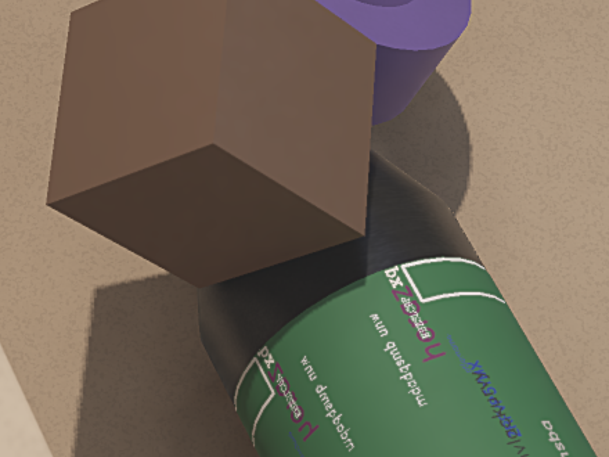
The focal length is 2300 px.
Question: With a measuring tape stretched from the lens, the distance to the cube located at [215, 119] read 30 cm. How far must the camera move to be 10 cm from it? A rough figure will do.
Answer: 20 cm

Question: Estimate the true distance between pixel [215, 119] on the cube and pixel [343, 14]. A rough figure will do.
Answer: 5 cm

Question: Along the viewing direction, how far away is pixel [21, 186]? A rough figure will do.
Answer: 38 cm

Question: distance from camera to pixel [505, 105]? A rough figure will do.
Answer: 40 cm

